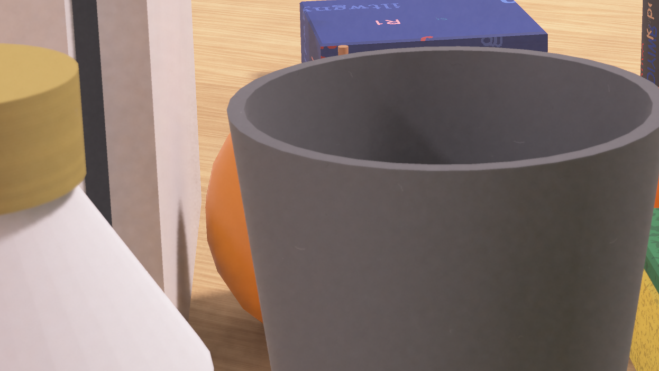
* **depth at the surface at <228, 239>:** 42.6 cm.
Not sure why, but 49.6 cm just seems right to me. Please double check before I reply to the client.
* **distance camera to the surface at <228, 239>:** 42.6 cm.
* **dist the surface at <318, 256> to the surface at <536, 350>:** 3.9 cm.
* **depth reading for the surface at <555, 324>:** 29 cm.
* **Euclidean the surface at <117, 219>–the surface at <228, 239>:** 5.2 cm.
